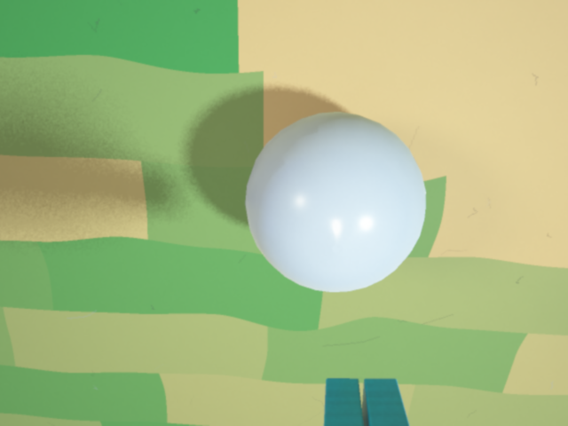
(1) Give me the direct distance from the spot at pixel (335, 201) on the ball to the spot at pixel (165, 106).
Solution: Roughly 0.081m.
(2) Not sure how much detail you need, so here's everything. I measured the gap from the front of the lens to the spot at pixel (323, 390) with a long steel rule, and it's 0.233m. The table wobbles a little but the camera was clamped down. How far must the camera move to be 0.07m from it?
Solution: That would be 0.163m.
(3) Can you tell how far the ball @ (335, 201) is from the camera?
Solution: That's 0.127m.
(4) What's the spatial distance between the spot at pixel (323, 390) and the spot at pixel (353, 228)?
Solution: Straight line: 0.133m.
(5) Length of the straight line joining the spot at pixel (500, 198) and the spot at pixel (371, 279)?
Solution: 0.074m
